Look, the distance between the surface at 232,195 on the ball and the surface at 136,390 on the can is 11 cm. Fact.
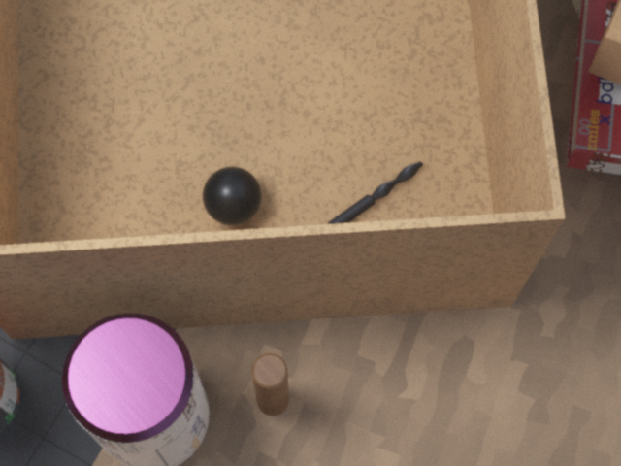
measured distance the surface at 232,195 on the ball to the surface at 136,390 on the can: 11 cm
